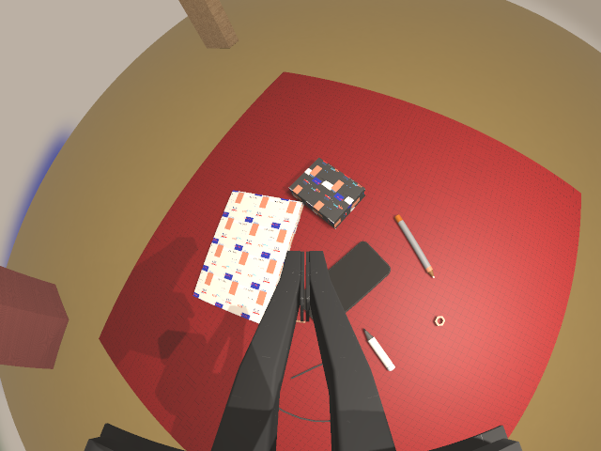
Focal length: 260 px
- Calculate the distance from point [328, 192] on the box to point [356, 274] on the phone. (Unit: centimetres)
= 15.7
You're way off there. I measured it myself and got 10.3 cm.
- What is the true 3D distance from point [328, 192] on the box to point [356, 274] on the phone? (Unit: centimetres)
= 10.3
